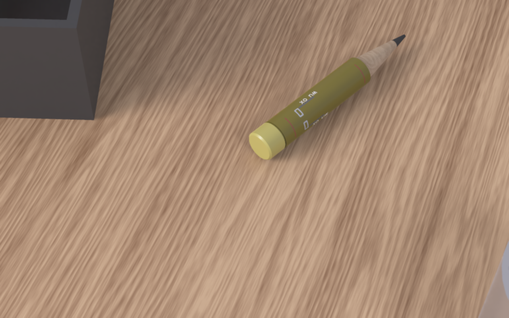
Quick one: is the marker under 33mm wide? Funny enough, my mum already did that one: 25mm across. yes
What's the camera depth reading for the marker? 772mm from the camera.
